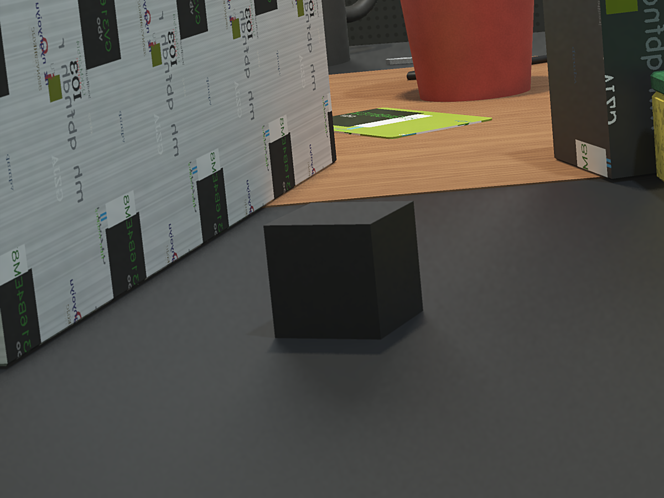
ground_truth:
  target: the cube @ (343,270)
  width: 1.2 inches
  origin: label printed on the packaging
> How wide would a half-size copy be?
0.6 inches
